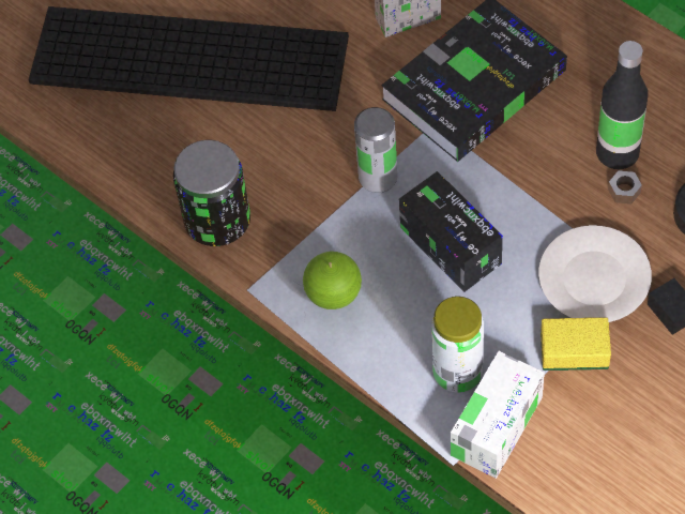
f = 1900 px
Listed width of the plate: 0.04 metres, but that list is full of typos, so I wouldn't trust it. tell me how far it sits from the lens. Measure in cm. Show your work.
Physical size: about 14.7 cm
Endpoints: (539, 266), (651, 279)
Apparent size = sqrt((651 - 539)^2 + (279 - 266)^2) = 113 px
Depth = focal length * physical size / apparent size = 1900 * 14.7 / 113 = 247.2 cm
